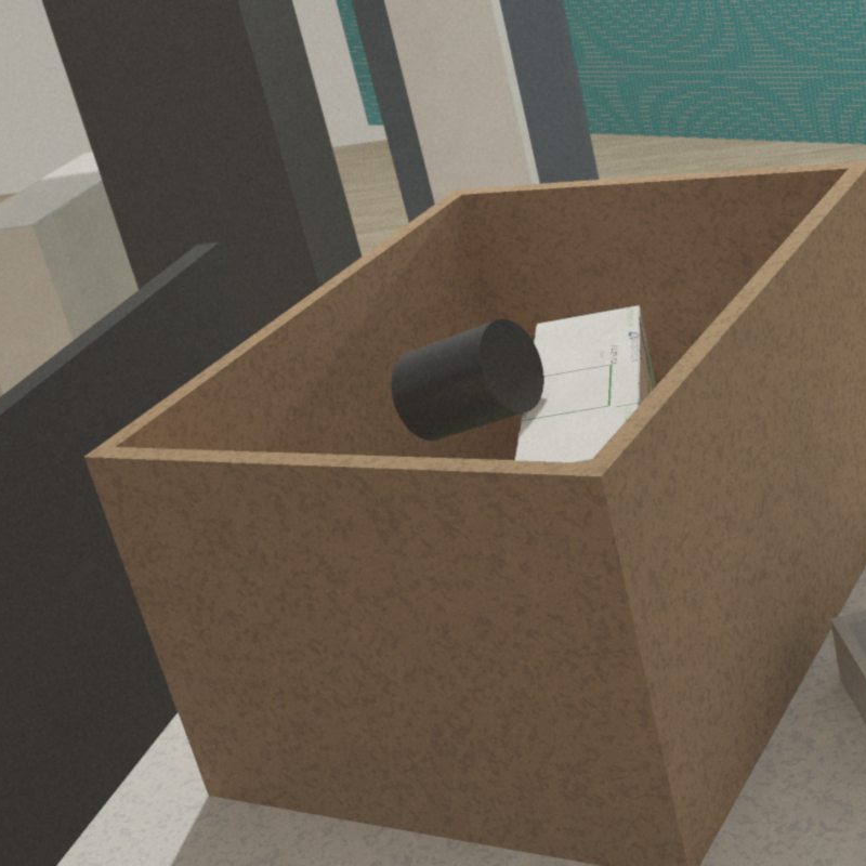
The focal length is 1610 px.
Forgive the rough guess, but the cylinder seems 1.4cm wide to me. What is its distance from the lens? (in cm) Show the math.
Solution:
Physical size ≈ 5.2 cm
Opposite edges: (452, 337), (482, 426)
Size in pixels = √((482 − 452)² + (426 − 337)²) = 94 px
Depth = focal length × physical size ÷ size in pixels = 1610 × 5.2 ÷ 94 = 89.1 cm
